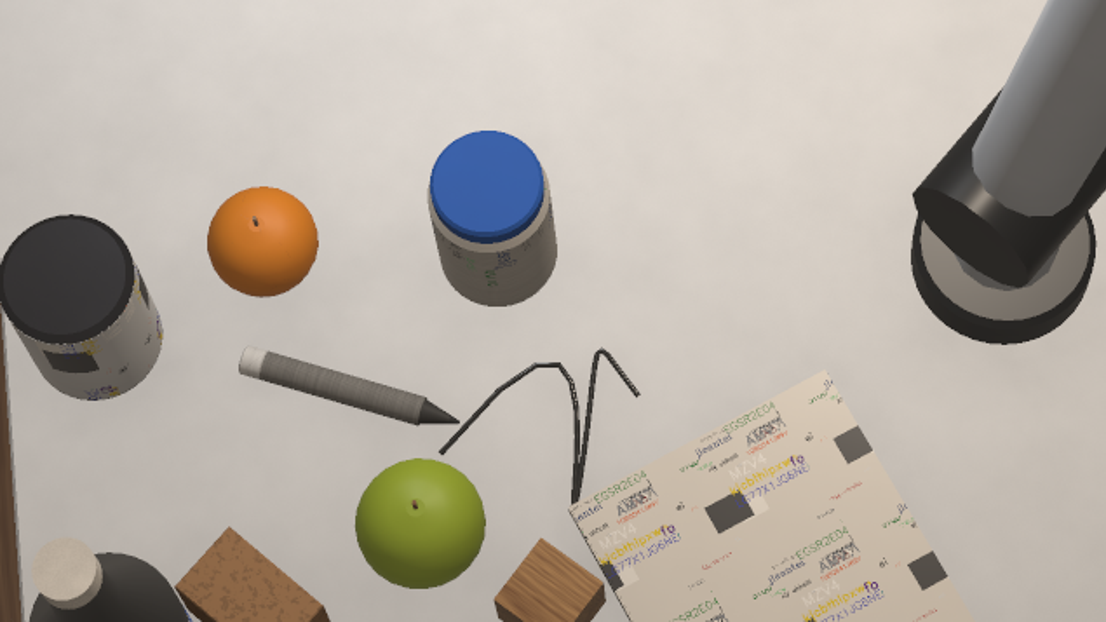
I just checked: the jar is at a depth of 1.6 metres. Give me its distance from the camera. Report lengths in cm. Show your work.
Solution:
Depth = 160.0 cm, as given
No estimate is needed, so the answer is 160.0 cm.
